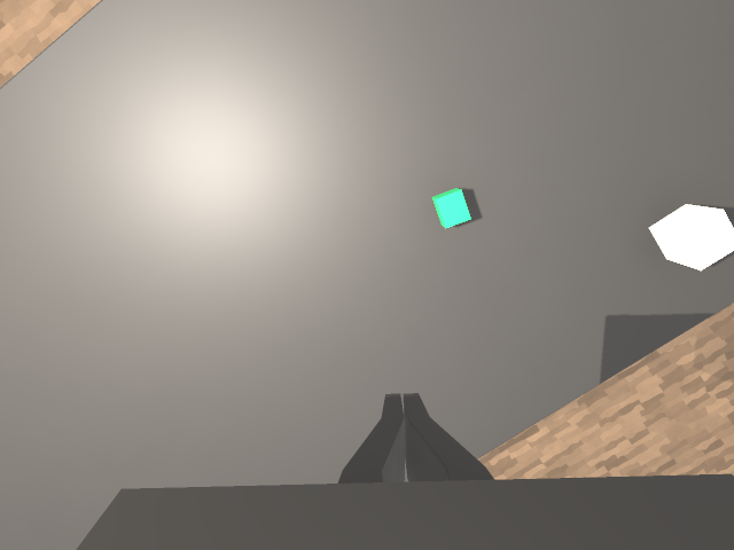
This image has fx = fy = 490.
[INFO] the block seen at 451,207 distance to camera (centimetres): 39
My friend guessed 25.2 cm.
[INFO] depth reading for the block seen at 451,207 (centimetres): 39
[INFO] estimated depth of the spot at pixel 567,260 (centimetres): 42.3
